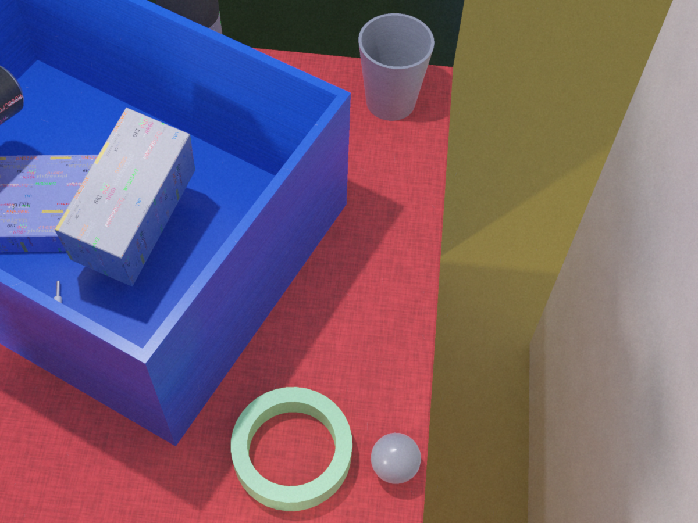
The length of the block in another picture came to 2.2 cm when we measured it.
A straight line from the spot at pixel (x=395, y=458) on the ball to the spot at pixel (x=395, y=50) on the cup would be 45.1 cm long.
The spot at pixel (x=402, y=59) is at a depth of 103.1 cm.
